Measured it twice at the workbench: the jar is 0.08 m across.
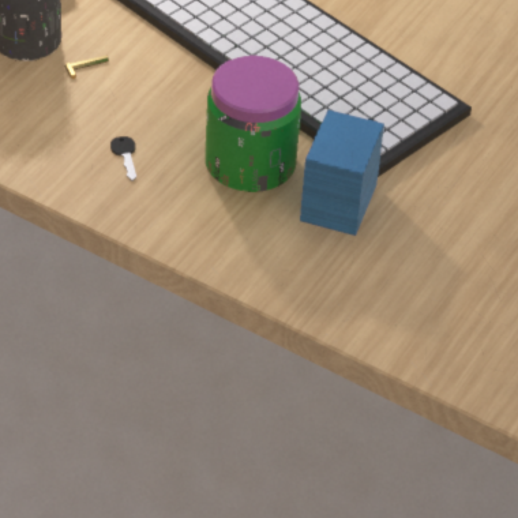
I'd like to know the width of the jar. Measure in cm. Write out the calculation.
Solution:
True size ≈ 8.0 cm (from the question)
There's nothing to calculate: the width is 8.0 cm.
